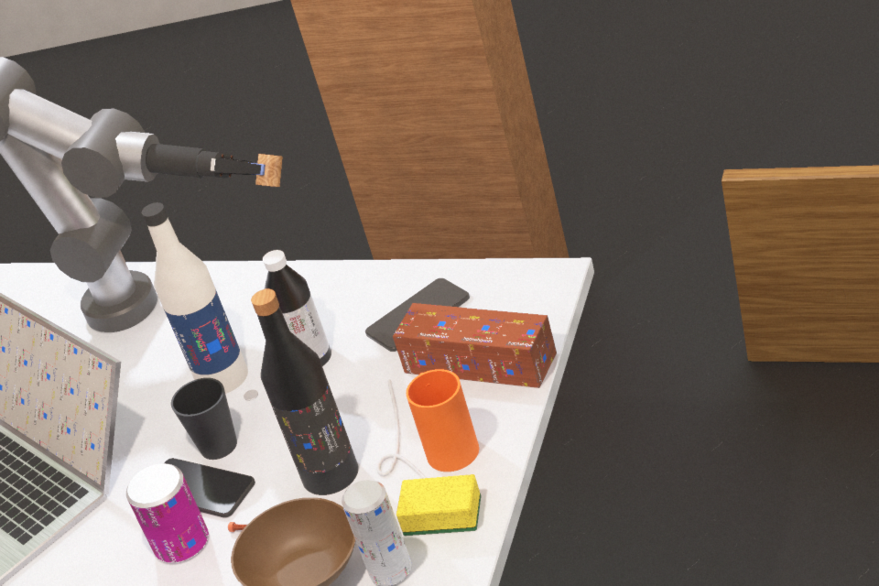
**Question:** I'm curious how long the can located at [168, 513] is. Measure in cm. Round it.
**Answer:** 13 cm

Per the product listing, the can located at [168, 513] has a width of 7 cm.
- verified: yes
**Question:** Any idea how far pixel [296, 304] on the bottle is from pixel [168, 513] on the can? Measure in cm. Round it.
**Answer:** 35 cm

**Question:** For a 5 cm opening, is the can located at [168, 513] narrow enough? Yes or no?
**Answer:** No

